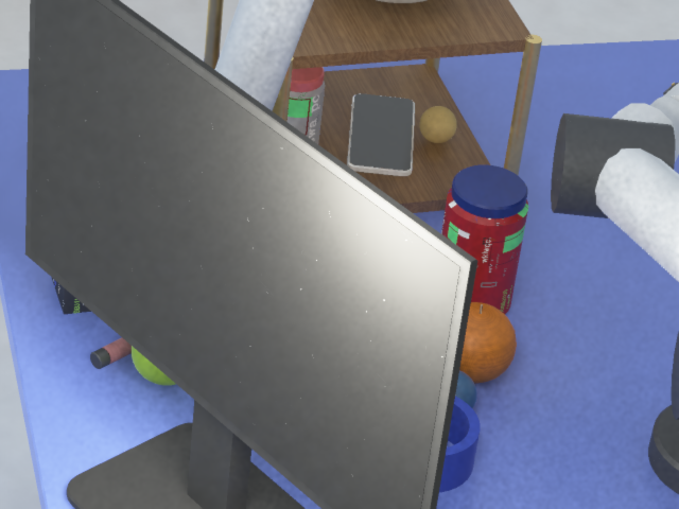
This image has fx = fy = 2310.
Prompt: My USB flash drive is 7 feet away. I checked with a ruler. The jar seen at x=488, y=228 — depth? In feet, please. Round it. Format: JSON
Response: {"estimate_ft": 8}

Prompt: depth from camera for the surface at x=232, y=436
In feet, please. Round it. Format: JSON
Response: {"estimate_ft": 7}

